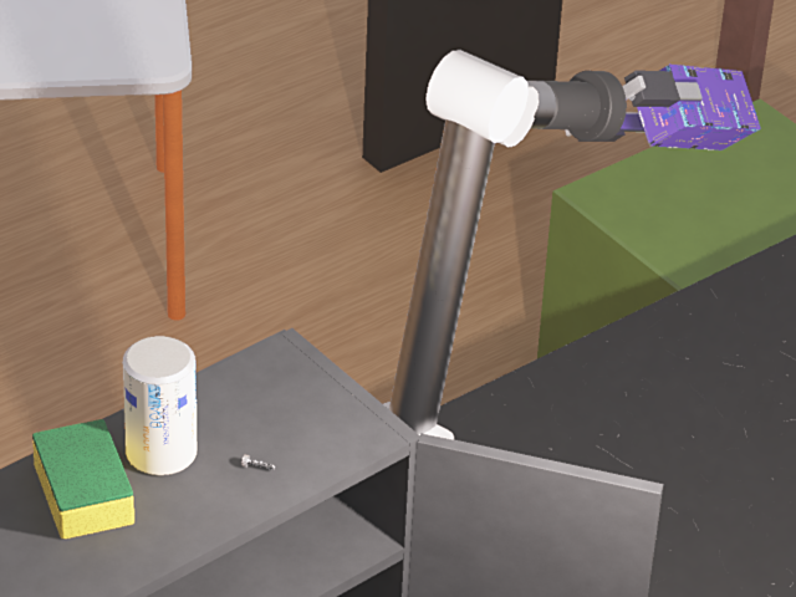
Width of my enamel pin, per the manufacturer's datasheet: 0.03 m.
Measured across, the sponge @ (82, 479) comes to 0.08 m.
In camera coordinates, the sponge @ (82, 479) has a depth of 2.44 m.
